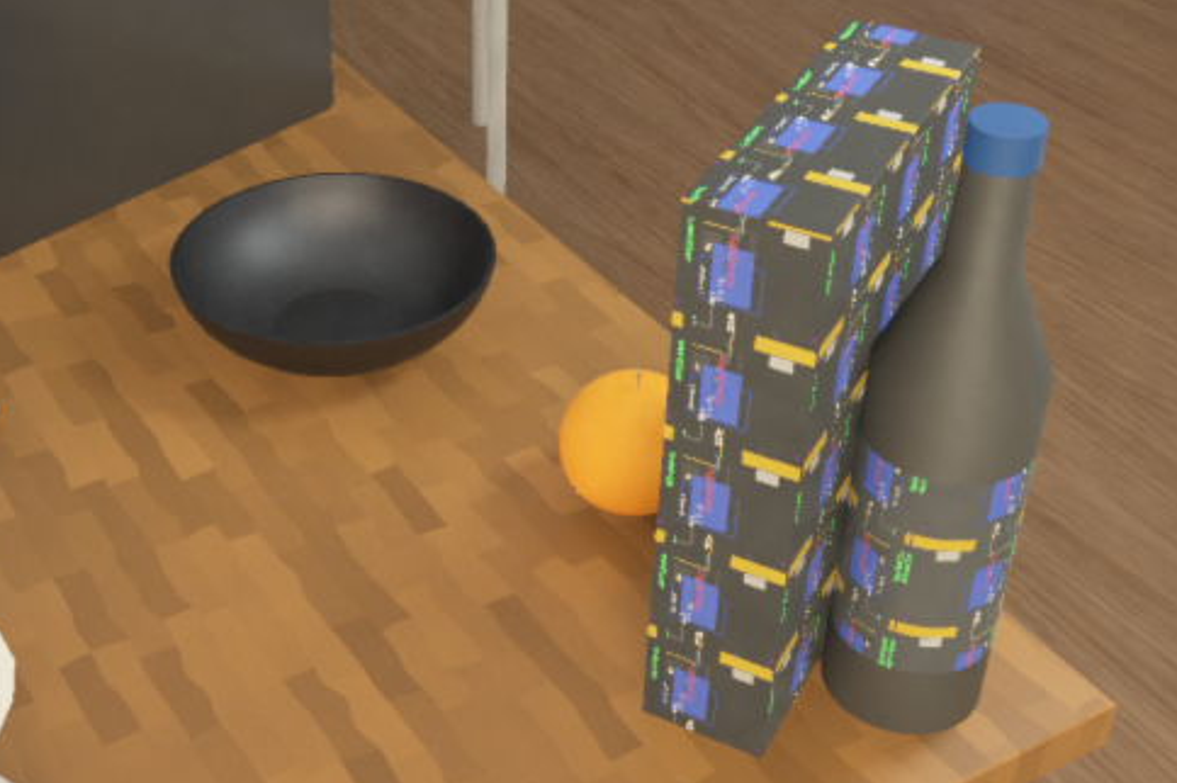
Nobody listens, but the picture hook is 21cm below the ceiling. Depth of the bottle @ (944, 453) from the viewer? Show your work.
Actual size: about 7.2 cm
Edges: (865, 400), (1039, 435)
Apparent size = sqrt((1039 - 865)^2 + (435 - 400)^2) = 177 px
Focal length: about 1780 px
Distance = focal length * actual size / apparent size = 1780 * 7.2 / 177 = 72.4 cm
